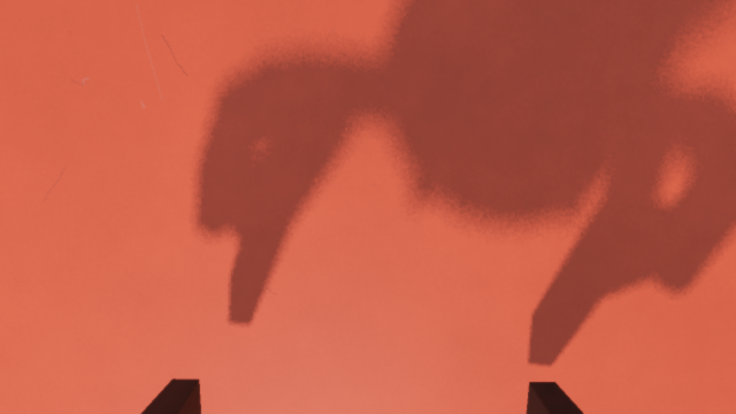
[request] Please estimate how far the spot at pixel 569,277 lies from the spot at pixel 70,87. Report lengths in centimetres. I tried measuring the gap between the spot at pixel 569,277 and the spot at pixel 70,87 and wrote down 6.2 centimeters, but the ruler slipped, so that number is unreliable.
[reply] 13.4 centimeters.
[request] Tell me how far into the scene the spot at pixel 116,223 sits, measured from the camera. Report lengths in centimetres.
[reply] 11.2 centimeters.
